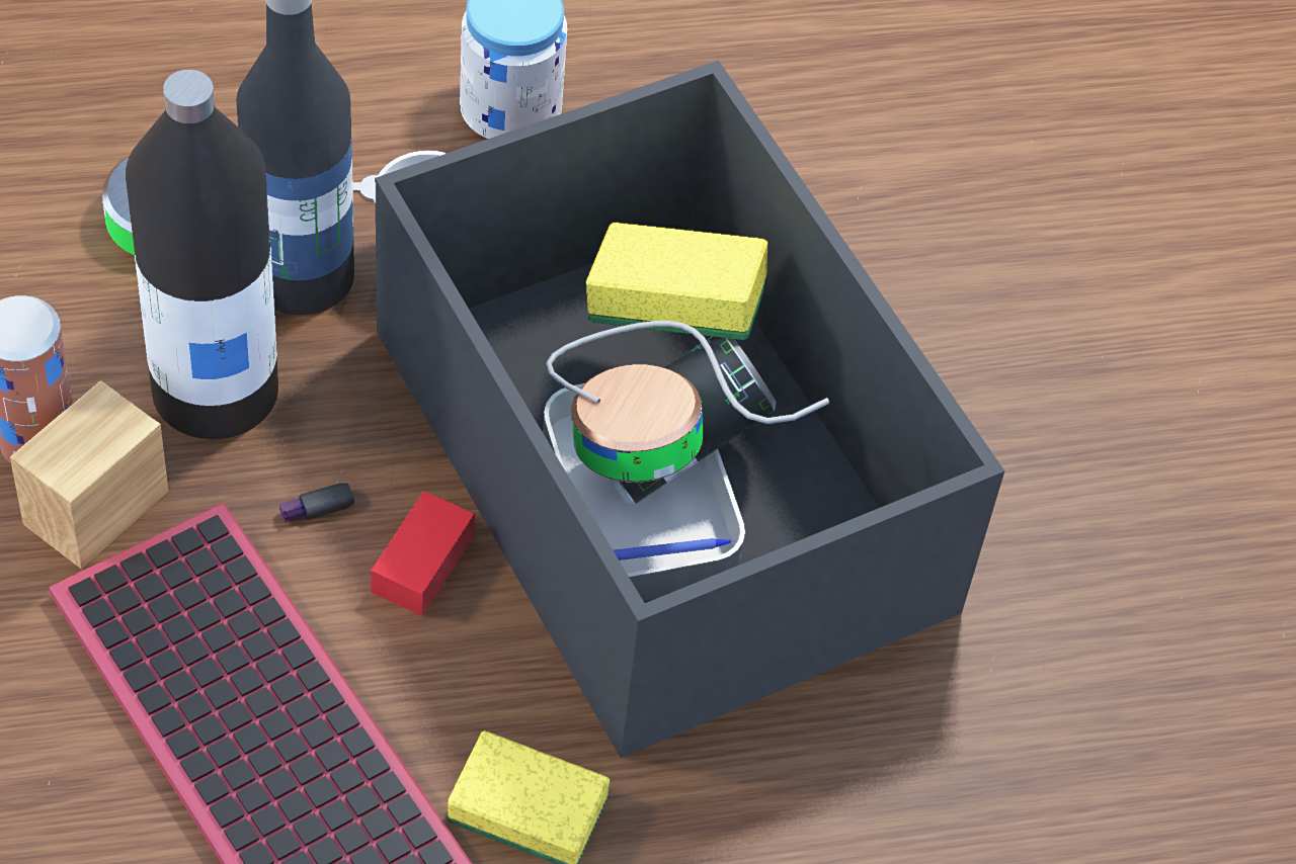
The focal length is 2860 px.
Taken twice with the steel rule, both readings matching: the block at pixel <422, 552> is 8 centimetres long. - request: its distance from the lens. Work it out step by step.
Physical size ≈ 8.0 cm (given)
Edges: (391, 601), (453, 504)
Apparent size = sqrt((453 - 391)^2 + (601 - 504)^2) = 115 px
Depth = focal length * physical size / apparent size = 2860 * 8.0 / 115 = 199.0 cm
